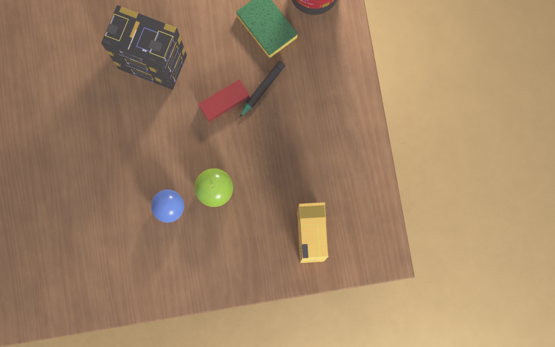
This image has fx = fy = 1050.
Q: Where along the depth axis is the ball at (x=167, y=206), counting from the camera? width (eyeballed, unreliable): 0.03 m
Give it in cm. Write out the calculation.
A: True span: about 5.6 cm
Opposite edges: (151, 206), (184, 206)
Span in pixels = 184 - 151 = 33 px
Depth = focal length * true span / span in pixels = 1050 * 5.6 / 33 = 178.2 cm
